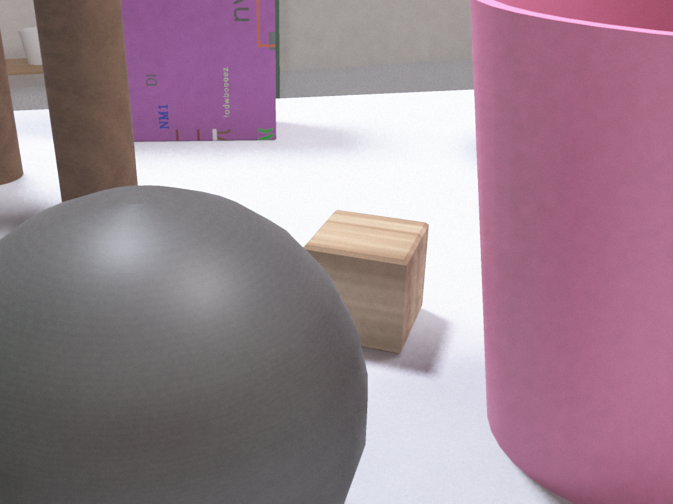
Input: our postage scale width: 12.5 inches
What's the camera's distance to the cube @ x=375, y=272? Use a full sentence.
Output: The depth of the cube @ x=375, y=272 is 7.2 inches.
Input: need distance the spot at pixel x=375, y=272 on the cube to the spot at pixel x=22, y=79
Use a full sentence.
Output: A string stretched from the spot at pixel x=375, y=272 on the cube to the spot at pixel x=22, y=79 would measure 125.6 inches.
